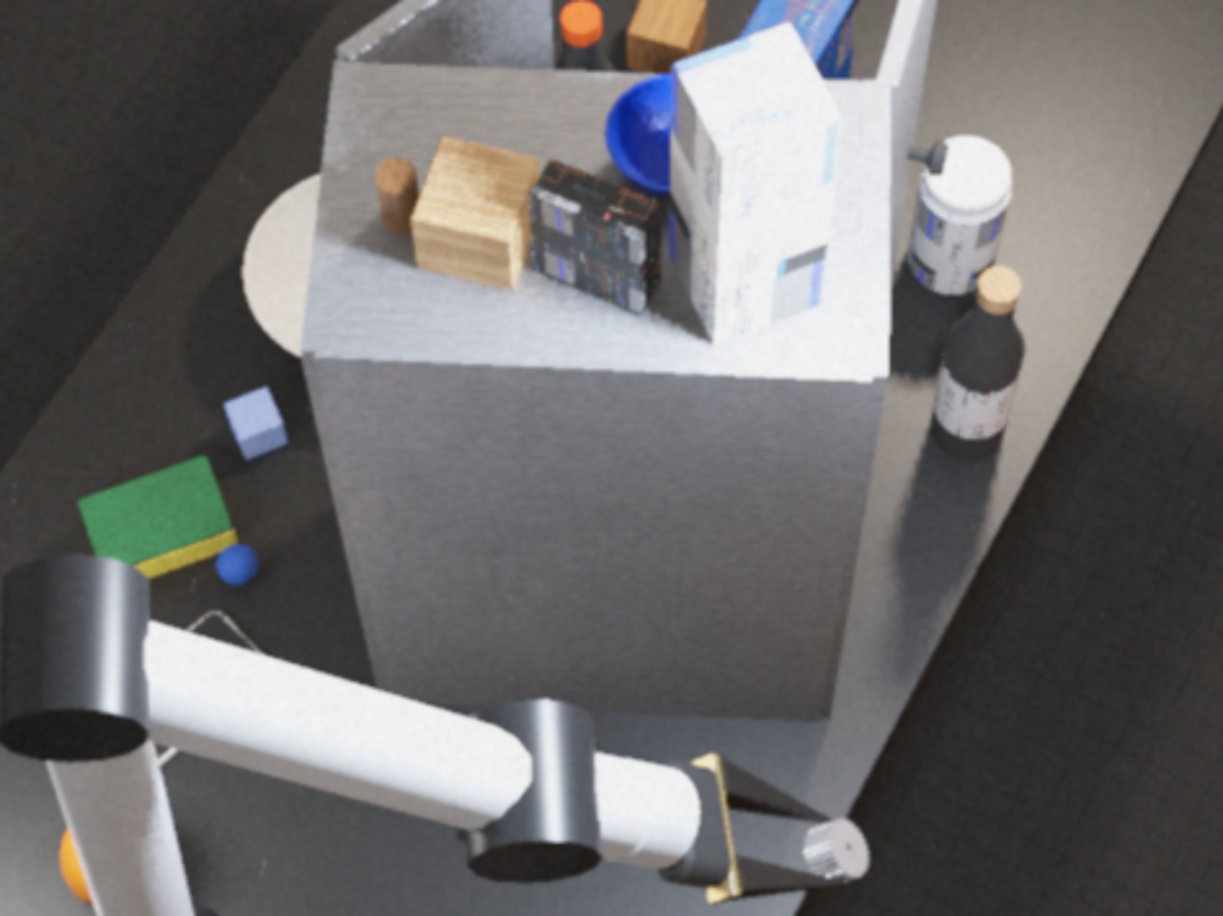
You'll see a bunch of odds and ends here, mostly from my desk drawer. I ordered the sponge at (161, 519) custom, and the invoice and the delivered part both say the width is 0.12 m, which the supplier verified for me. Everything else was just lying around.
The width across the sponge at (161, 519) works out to 0.12 m.
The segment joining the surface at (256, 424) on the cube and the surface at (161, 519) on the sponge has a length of 0.13 m.
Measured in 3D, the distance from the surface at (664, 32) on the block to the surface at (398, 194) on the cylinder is 0.88 m.
